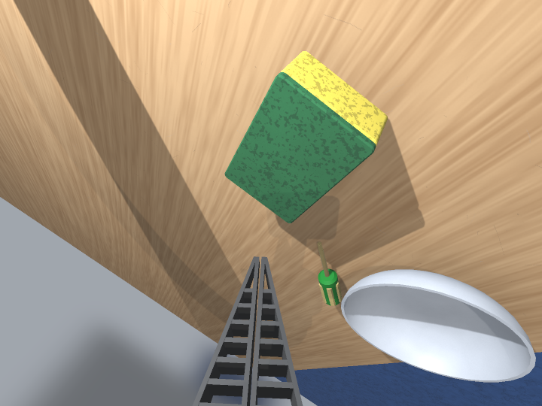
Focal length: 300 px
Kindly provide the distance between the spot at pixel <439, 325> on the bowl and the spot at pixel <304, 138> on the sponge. 27.2 centimetres
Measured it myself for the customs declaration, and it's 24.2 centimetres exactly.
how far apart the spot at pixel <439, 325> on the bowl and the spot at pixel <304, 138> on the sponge 24.2 centimetres
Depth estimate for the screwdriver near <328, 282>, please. 29.8 centimetres
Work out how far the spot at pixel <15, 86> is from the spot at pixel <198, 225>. 27.1 centimetres
